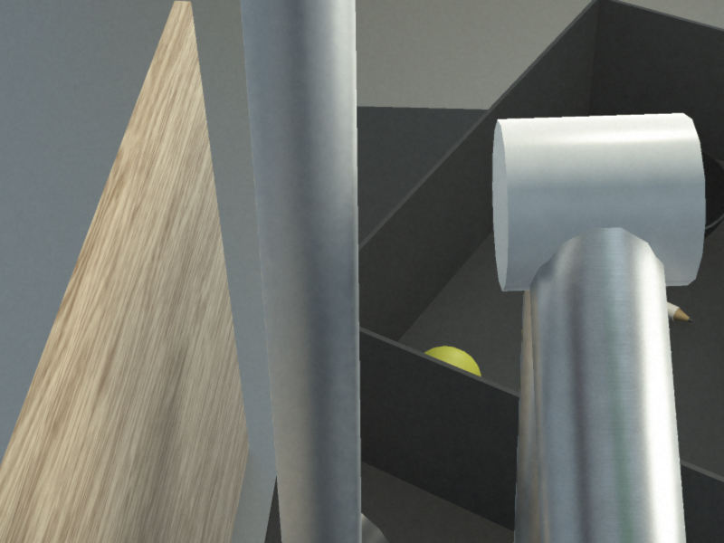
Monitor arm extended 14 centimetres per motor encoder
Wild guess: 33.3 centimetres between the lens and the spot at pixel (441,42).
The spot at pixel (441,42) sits 304.8 centimetres from the camera.
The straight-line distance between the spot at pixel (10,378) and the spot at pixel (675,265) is 173.3 centimetres.
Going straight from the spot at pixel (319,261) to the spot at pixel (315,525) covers 24 centimetres.
